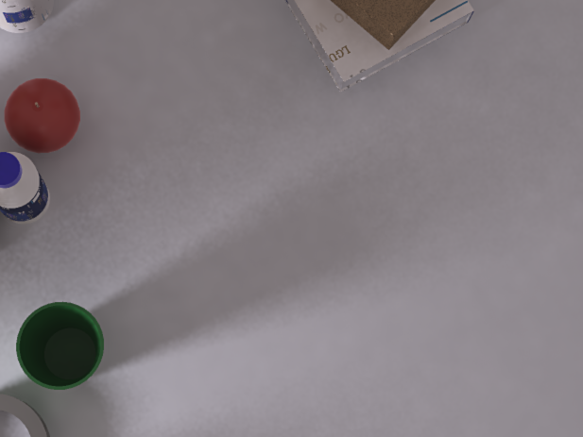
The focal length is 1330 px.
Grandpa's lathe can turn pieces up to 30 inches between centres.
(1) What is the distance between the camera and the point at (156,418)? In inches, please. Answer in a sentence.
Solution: The z-distance from the camera to the point at (156,418) is 49.4 inches.
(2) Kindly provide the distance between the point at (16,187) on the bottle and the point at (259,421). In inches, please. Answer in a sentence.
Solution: Taking depth into account, the point at (16,187) on the bottle and the point at (259,421) are 12.5 inches apart.
